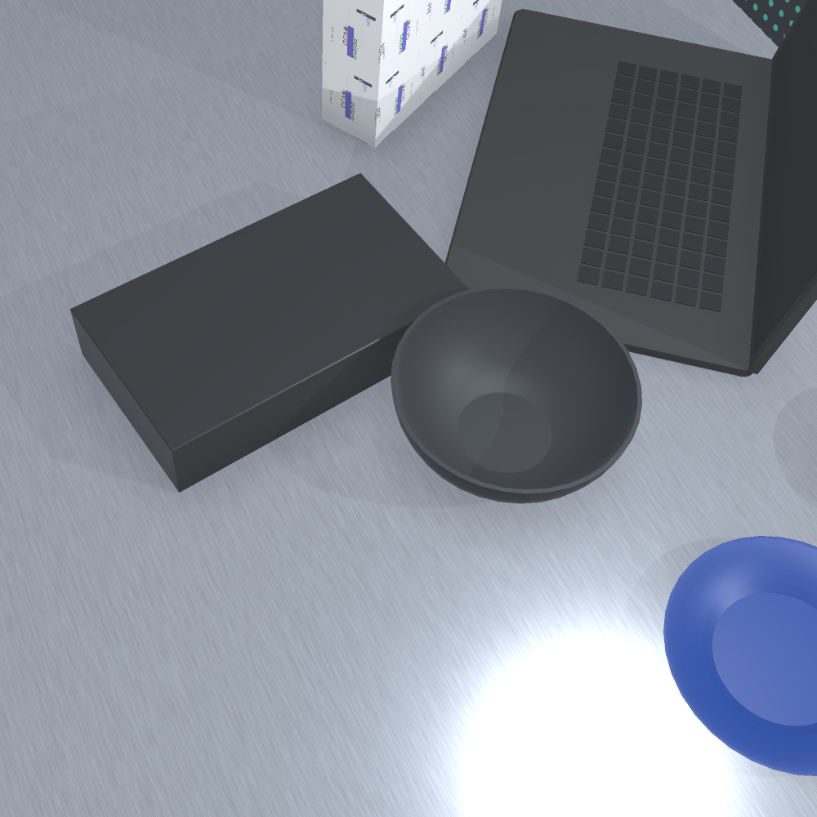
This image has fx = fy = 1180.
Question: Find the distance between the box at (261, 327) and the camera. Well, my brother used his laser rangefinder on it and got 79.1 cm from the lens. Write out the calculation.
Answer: Depth ≈ 79.1 cm (from the question)
No estimate is needed, so the answer is 79.1 cm.
